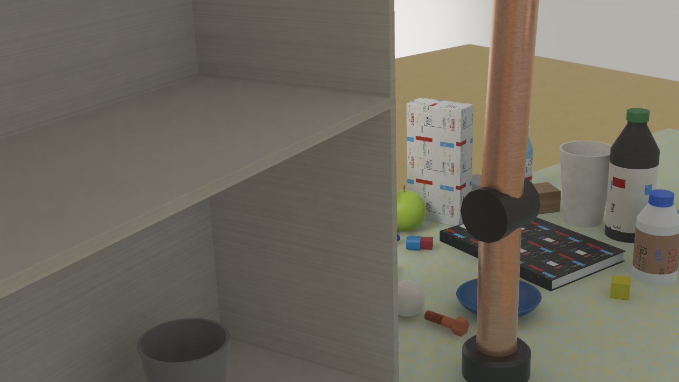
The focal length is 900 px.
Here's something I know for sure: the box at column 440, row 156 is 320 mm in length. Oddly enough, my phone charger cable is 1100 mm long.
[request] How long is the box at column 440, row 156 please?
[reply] 320 mm.
